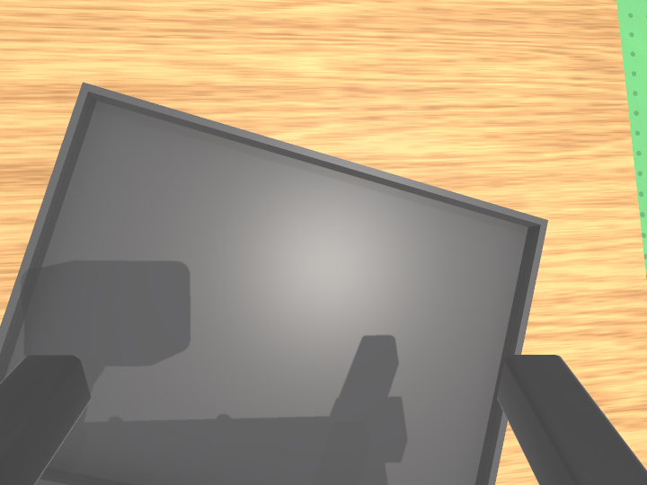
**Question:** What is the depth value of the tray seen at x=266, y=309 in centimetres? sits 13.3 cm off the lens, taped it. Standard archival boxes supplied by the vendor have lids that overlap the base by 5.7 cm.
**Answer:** 13.3

